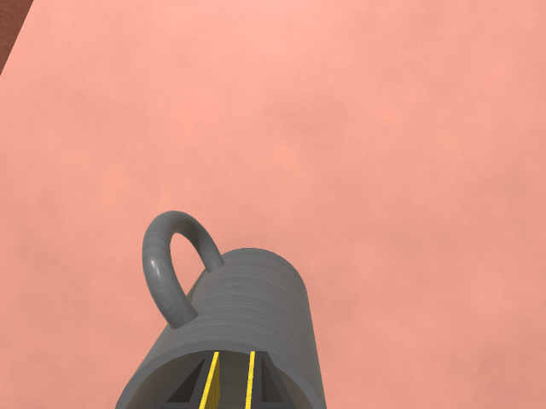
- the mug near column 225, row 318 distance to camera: 5.2 inches
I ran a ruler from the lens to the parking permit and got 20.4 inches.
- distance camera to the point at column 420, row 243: 8.9 inches
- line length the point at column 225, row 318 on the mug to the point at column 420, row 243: 5.4 inches
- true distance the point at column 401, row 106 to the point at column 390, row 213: 2.3 inches
